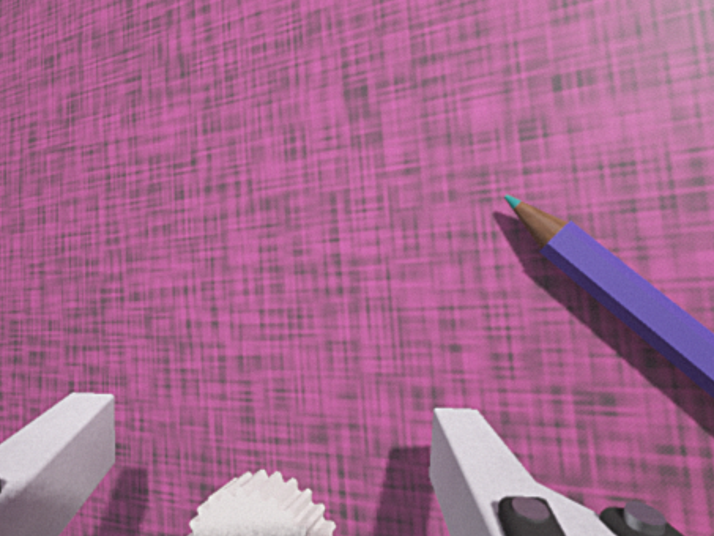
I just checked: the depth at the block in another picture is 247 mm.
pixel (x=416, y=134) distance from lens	127 mm
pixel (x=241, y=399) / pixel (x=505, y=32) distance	127 mm
